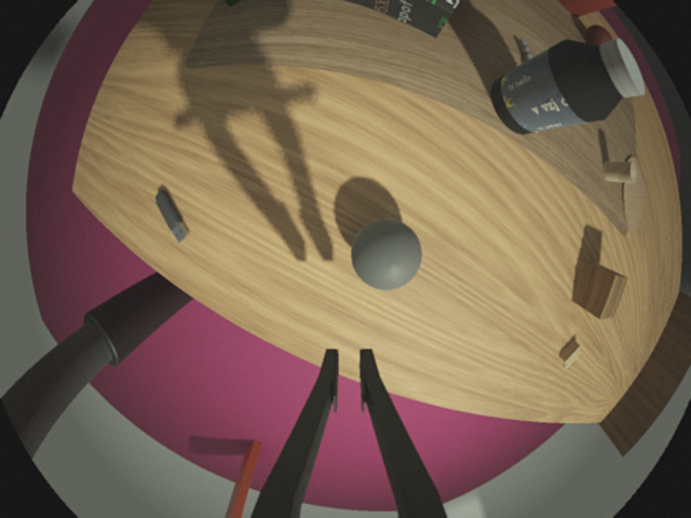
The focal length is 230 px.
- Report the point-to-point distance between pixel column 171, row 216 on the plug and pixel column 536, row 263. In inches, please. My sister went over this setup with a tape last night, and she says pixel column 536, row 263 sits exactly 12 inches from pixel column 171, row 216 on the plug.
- 12 inches
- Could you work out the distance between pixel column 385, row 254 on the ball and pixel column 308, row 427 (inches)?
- 3.4 inches
